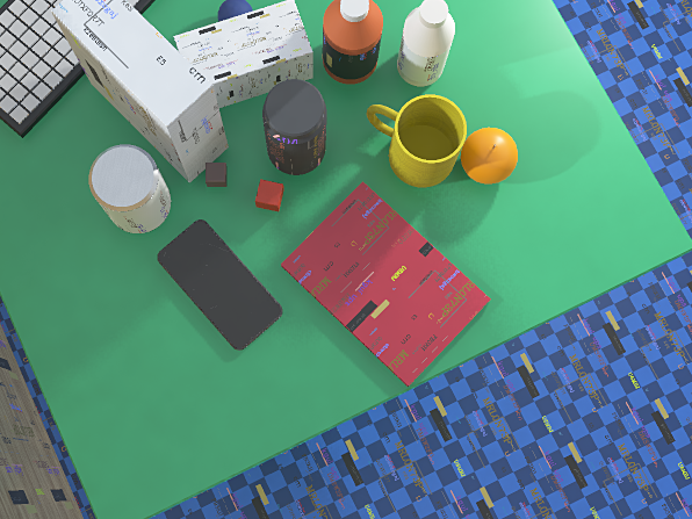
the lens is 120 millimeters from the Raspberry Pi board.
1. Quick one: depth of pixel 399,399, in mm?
Looks like 1825 millimeters.
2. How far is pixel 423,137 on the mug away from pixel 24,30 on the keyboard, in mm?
About 488 millimeters.
